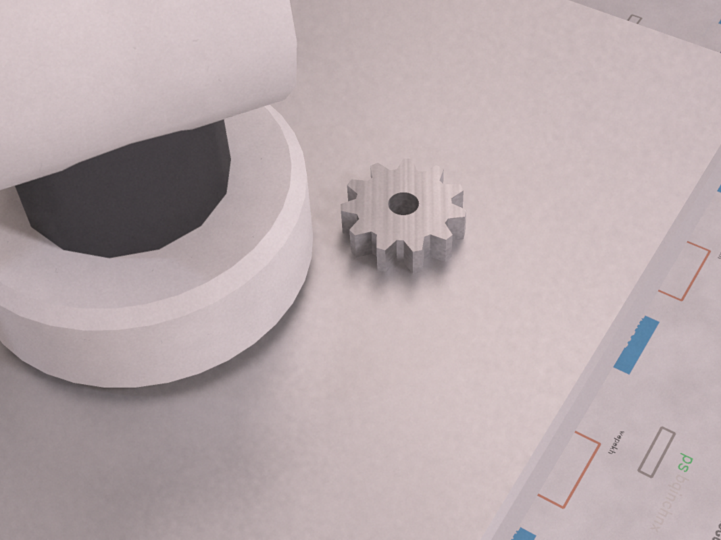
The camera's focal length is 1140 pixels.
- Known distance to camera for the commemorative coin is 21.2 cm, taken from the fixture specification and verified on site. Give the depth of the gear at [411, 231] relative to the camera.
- 34.1 cm
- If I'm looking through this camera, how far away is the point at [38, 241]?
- 31.1 cm
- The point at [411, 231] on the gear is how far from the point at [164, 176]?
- 8.3 cm
